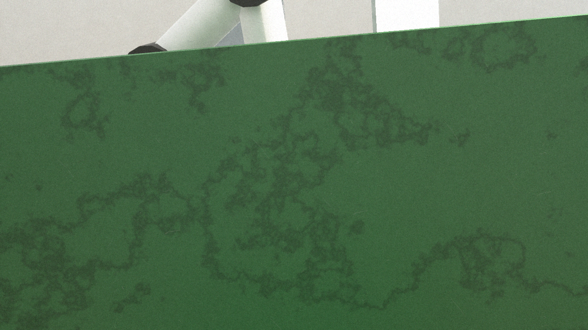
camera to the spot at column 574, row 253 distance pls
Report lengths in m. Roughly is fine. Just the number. 1.07
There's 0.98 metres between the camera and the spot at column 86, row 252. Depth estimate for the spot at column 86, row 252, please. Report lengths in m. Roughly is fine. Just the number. 0.98
